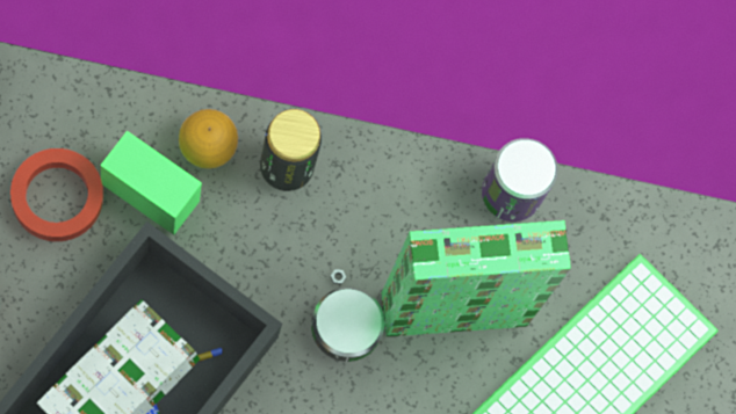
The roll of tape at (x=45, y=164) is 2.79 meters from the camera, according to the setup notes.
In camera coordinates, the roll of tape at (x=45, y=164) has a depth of 2.79 meters.
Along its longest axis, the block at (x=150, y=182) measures 0.12 meters.
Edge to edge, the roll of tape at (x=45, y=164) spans 0.11 meters.
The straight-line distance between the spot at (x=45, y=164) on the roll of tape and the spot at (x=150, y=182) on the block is 0.14 meters.
